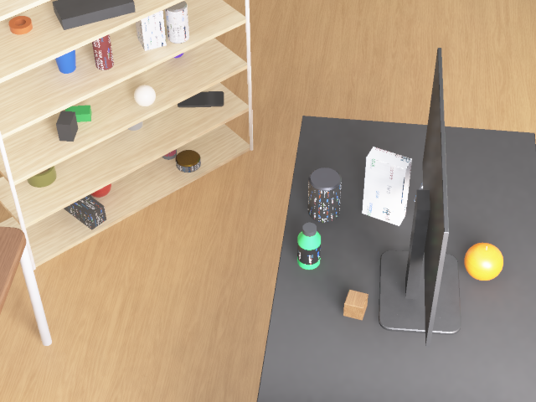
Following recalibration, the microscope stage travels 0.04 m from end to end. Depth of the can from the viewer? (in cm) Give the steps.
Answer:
True size ~ 12.5 cm
Endpoints: (324, 167), (324, 222)
Size in the image = 222 - 167 = 55 px
Focal length ~ 1020 px
Distance from the camera = focal length * true size / size in the image = 1020 * 12.5 / 55 = 231.8 cm
